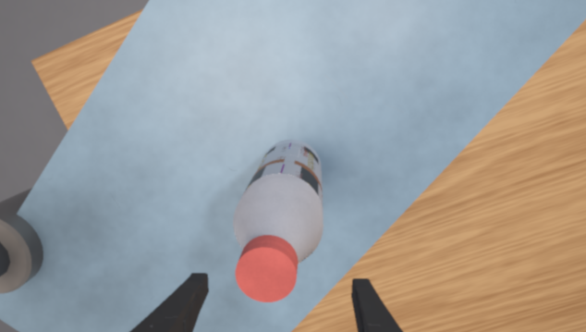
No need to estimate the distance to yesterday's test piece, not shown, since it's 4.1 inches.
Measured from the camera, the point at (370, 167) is 13.9 inches away.
